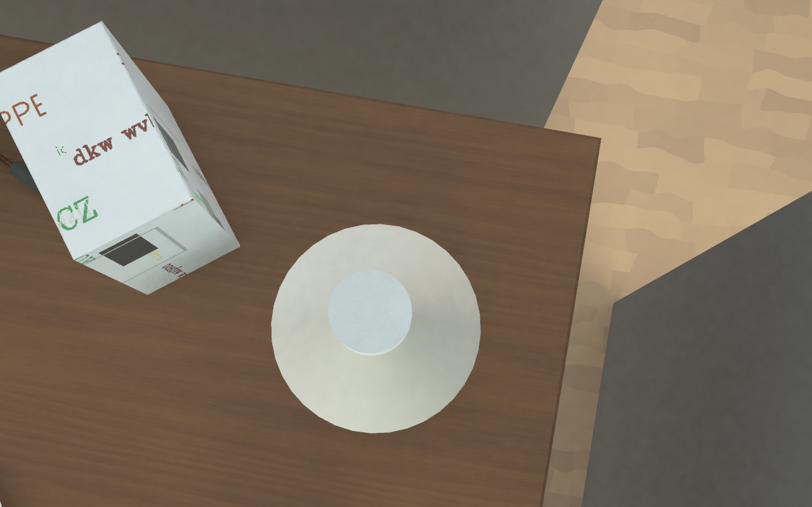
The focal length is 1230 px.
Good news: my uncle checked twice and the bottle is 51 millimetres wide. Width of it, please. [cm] 5.1cm
